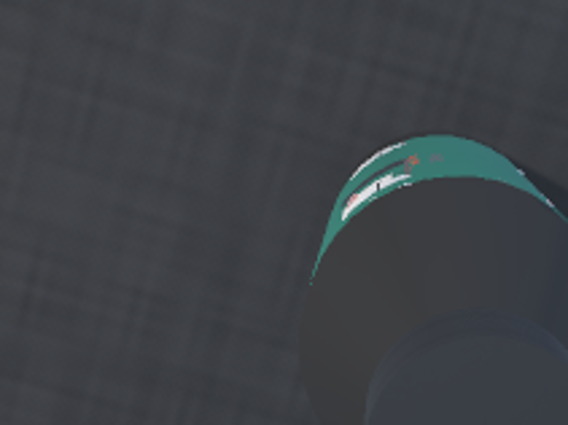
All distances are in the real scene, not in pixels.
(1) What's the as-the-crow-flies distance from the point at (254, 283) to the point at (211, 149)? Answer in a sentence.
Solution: As the crow flies, the point at (254, 283) to the point at (211, 149) is 3.6 centimeters.
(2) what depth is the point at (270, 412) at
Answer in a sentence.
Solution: The camera is separated from the point at (270, 412) by 27.6 centimeters.
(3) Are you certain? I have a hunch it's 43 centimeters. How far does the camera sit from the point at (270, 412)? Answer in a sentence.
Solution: The camera is separated from the point at (270, 412) by 27.6 centimeters.
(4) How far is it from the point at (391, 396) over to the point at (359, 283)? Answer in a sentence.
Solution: The direct distance between the point at (391, 396) and the point at (359, 283) works out to 3.3 centimeters.
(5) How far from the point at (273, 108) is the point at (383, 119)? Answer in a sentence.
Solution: The direct distance between the point at (383, 119) and the point at (273, 108) works out to 2.8 centimeters.
